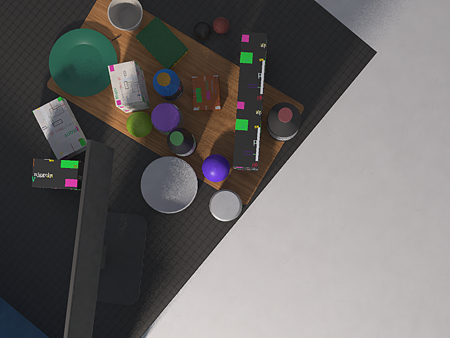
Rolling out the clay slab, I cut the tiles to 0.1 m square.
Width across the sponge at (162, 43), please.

approximately 0.07 m

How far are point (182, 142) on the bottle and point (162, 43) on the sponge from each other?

approximately 0.32 m

